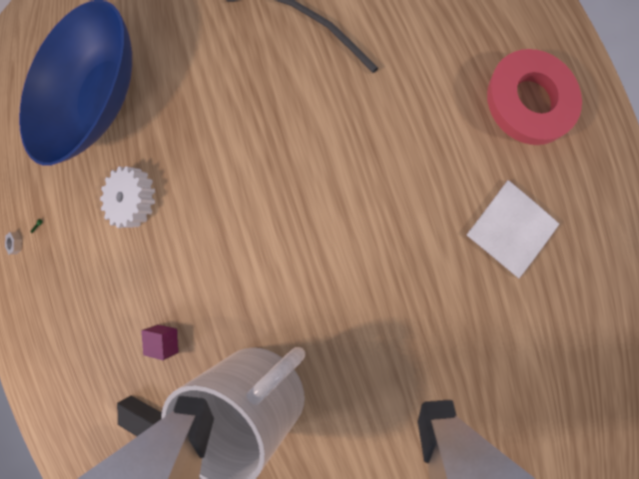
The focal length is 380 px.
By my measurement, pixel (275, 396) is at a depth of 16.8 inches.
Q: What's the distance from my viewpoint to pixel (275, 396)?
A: 16.8 inches
